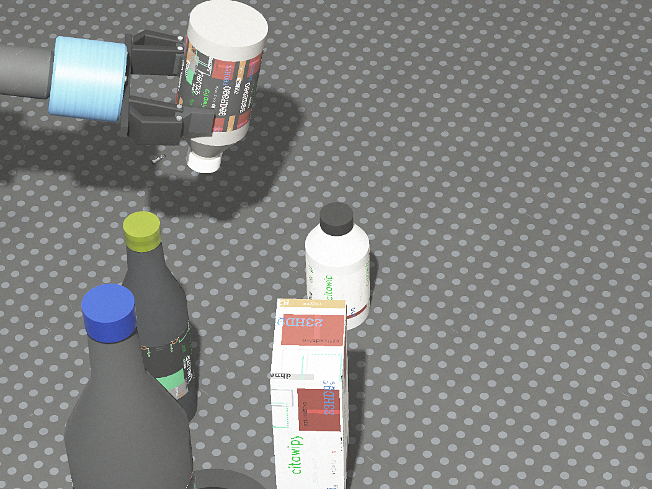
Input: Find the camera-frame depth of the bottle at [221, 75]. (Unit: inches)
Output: roughly 63.4 inches
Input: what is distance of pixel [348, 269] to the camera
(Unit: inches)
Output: roughly 69.1 inches
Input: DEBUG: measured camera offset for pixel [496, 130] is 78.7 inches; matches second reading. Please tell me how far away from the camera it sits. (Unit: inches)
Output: 78.7 inches
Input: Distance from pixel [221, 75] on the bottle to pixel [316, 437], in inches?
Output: roughly 12.1 inches
